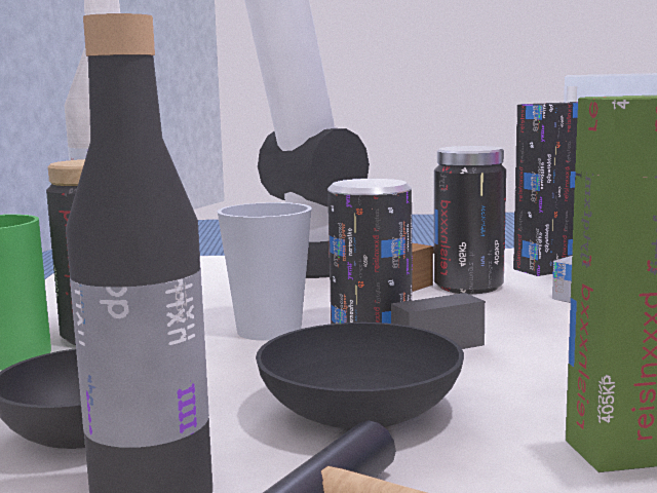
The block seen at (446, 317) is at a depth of 0.599 meters.
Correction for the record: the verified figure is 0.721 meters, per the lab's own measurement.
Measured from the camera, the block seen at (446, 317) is 0.721 meters away.
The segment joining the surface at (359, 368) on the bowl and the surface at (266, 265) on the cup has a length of 0.15 meters.
